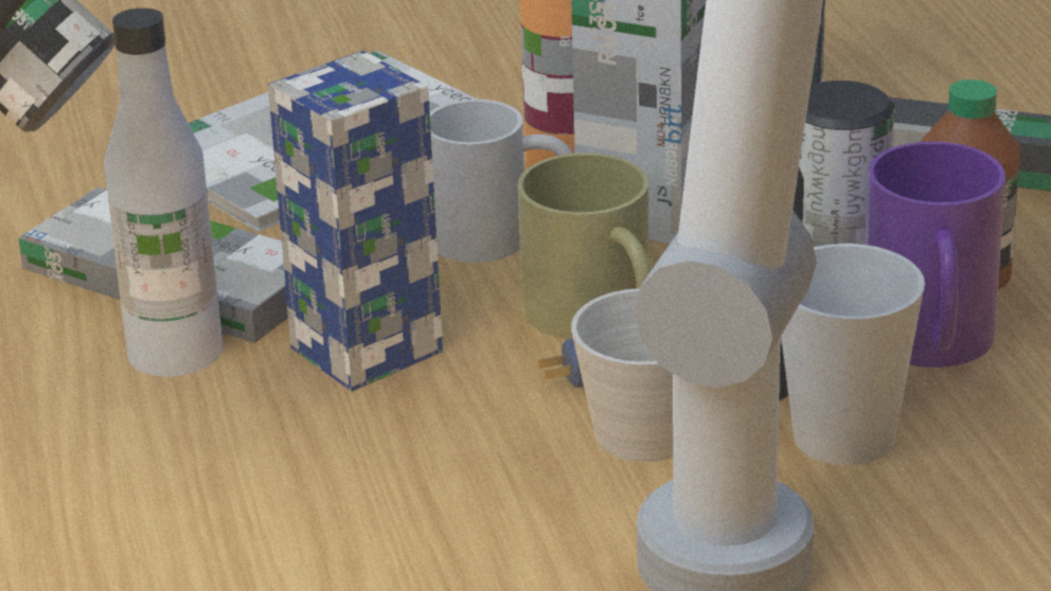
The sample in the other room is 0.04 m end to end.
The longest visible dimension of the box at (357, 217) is 0.2 m.
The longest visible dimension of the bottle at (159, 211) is 0.24 m.
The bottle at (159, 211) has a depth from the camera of 1.53 m.
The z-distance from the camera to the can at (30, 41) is 1.38 m.
